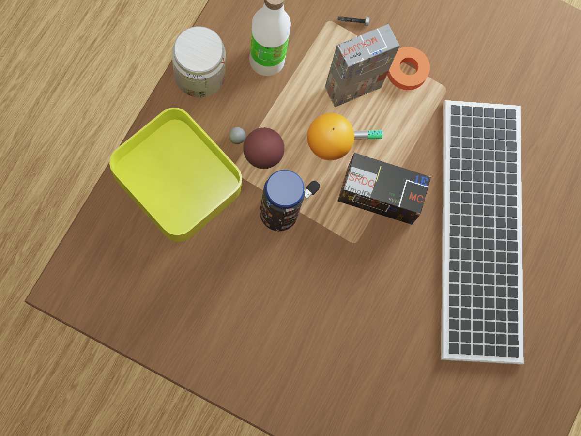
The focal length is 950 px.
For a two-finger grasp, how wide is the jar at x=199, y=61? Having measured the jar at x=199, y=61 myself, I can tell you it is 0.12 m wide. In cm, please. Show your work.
Real span = 12.0 cm (given)
There's nothing to calculate: the width is 12.0 cm.
